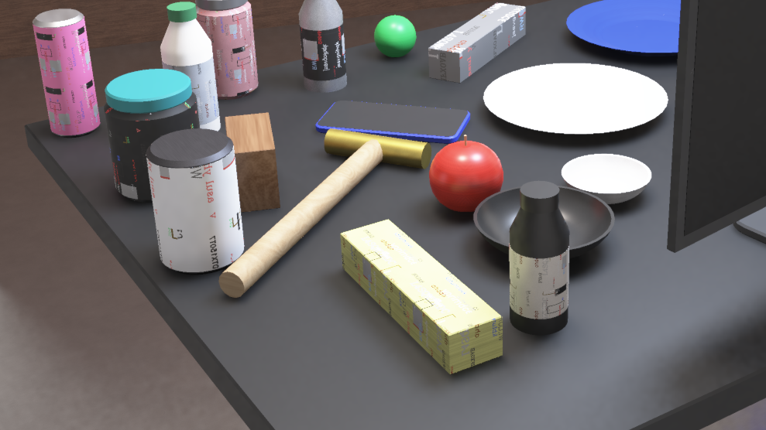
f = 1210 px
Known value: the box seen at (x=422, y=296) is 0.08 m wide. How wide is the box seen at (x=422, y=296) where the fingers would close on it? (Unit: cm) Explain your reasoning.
Real span = 8.0 cm (as stated)
There's nothing to calculate: the width is 8.0 cm.
